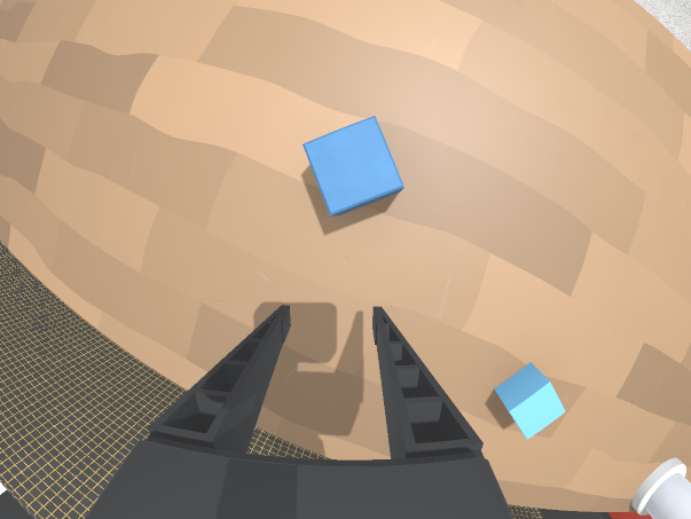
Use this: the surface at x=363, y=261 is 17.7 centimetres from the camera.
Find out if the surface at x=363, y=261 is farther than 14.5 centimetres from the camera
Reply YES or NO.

YES

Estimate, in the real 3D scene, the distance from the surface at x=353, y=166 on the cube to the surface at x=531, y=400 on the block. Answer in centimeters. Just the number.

15.1

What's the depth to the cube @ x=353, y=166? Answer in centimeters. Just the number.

13.8

